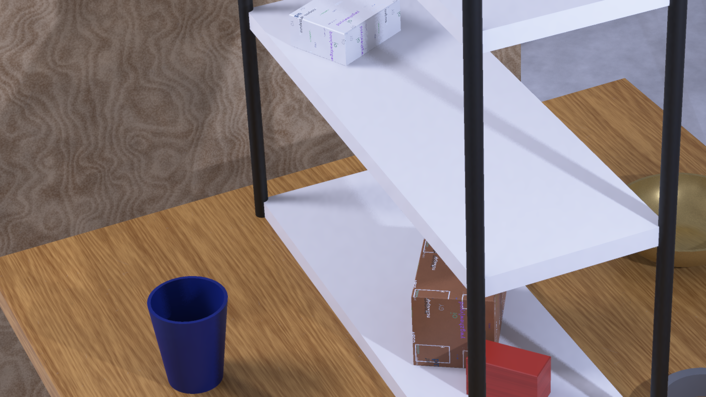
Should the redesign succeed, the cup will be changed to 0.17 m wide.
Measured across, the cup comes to 0.06 m.
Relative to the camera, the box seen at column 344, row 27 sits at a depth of 1.81 m.
